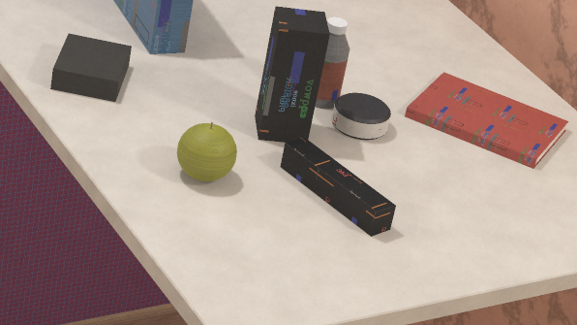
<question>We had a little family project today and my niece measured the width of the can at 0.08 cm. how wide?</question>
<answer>About 0.08 metres, going by the photo. Is 0.08 cm a typo?</answer>
